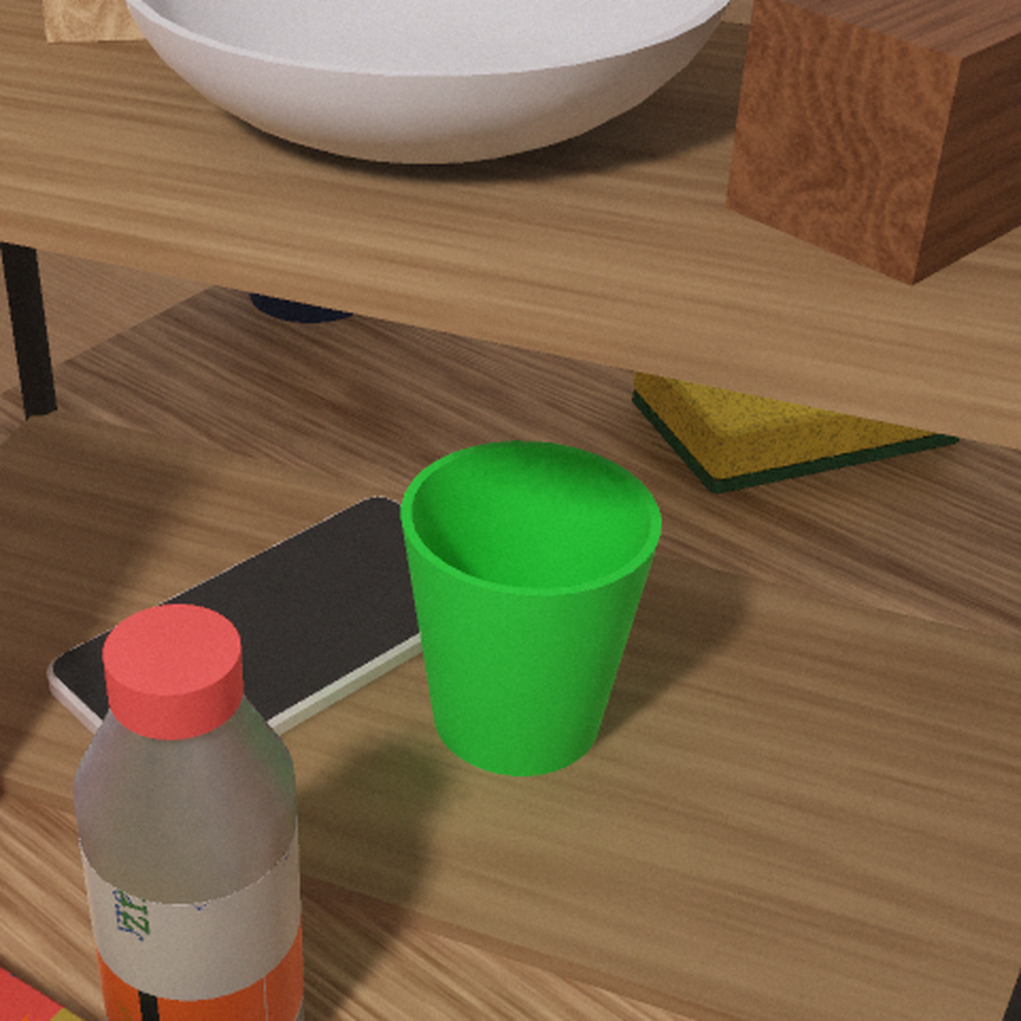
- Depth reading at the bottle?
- Its depth is about 365 mm.
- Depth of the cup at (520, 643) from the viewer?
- The camera is 462 mm from the cup at (520, 643).
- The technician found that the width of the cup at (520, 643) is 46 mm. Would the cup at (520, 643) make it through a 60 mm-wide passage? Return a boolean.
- True
